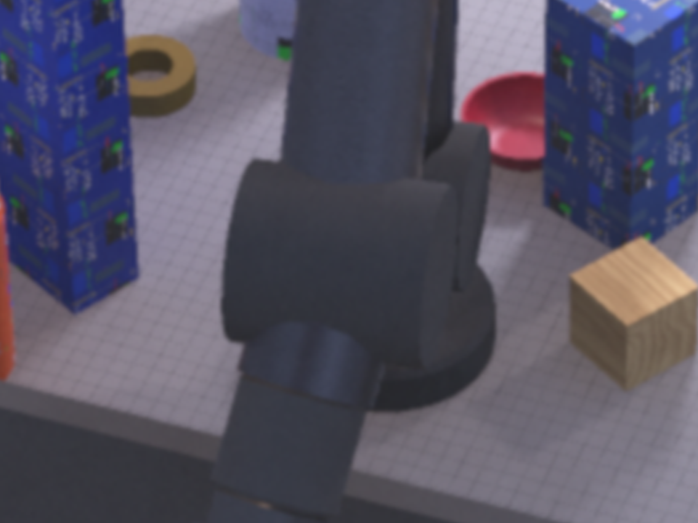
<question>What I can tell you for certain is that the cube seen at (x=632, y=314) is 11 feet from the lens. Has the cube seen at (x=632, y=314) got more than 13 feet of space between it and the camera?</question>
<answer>nope</answer>
